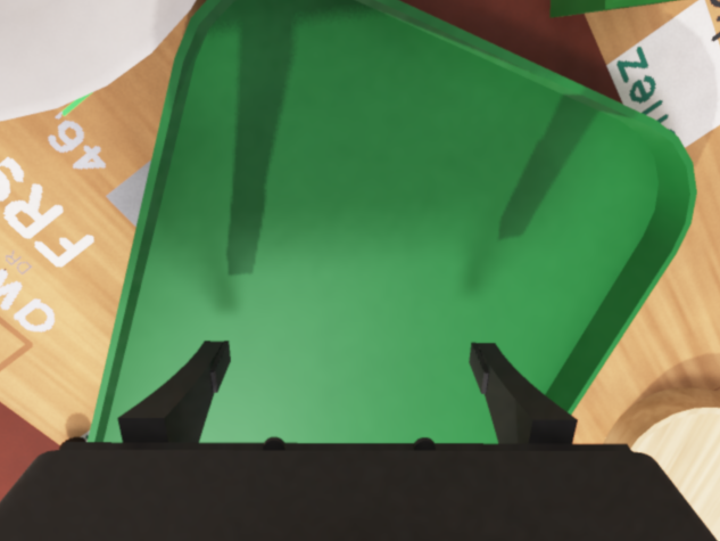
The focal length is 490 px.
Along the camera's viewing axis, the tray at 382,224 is 6.9 in out.
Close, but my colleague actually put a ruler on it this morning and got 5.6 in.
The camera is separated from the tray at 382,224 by 5.6 in.
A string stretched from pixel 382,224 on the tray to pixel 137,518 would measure 3.7 in.
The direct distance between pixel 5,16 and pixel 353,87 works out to 3.1 in.
